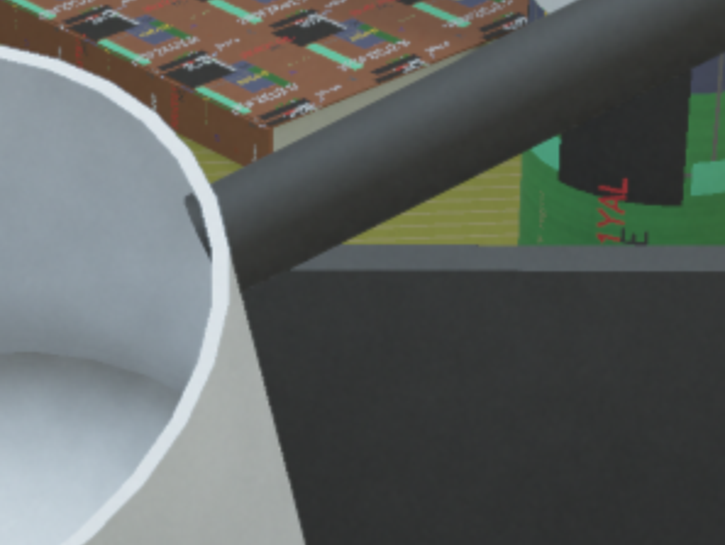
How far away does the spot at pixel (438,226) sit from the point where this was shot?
~1057 millimeters

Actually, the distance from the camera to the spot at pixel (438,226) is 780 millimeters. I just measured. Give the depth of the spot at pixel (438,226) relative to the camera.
780 millimeters

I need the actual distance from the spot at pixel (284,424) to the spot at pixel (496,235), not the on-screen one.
~194 millimeters

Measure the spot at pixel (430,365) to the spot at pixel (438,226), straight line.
~197 millimeters

